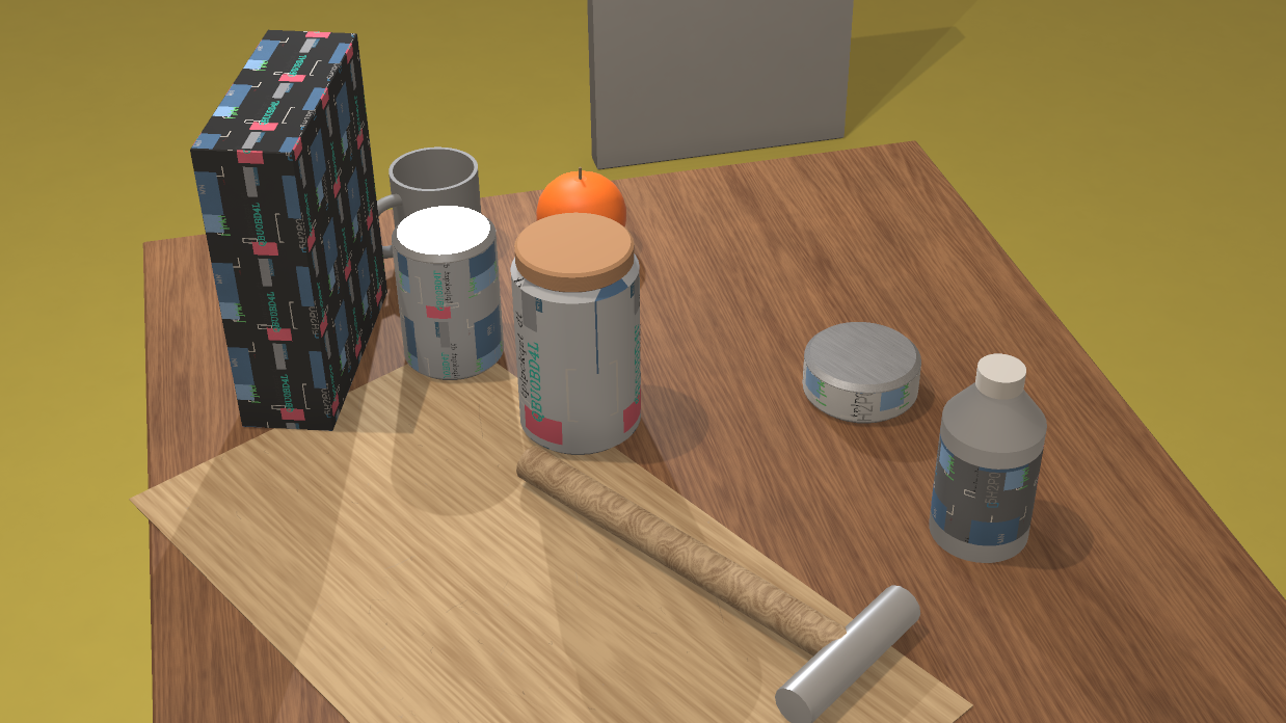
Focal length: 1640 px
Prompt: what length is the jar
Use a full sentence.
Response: The true length of the jar, not its pixel size, is 166mm.

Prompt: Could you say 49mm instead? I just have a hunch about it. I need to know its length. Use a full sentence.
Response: The true length of the jar, not its pixel size, is 166mm.

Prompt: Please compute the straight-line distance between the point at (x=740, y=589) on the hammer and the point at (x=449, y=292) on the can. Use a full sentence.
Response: The 3D distance between the point at (x=740, y=589) on the hammer and the point at (x=449, y=292) on the can comes to 315mm.

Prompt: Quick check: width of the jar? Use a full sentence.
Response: The width across the jar works out to 82mm.

